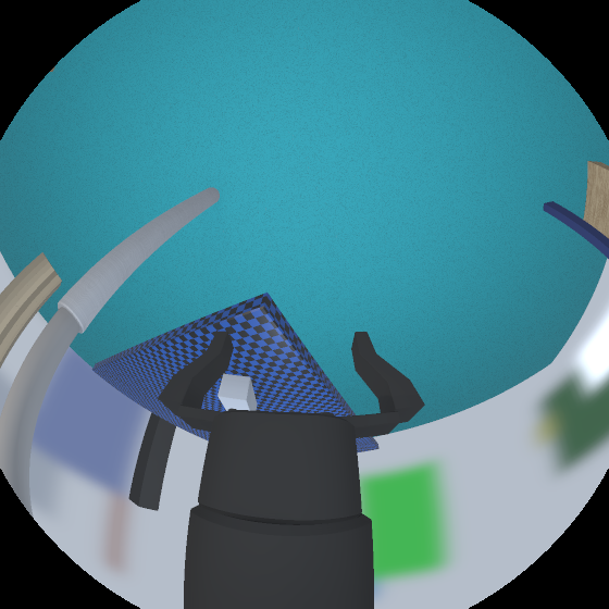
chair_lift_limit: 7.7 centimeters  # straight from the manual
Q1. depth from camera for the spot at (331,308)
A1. That's 142.1 centimeters.

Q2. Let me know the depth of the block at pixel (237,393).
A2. 32.7 centimeters, roughly.

